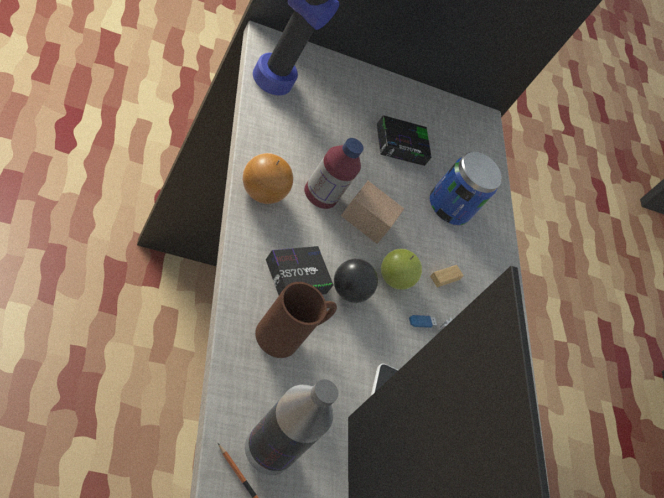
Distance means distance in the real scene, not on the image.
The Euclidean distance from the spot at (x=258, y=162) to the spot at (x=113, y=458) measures 840 millimeters.
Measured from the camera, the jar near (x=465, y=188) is 1490 millimeters away.
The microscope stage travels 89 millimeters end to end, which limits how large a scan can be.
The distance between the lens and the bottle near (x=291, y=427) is 1063 millimeters.
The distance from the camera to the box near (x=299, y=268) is 1331 millimeters.
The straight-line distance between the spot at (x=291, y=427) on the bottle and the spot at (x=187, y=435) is 973 millimeters.
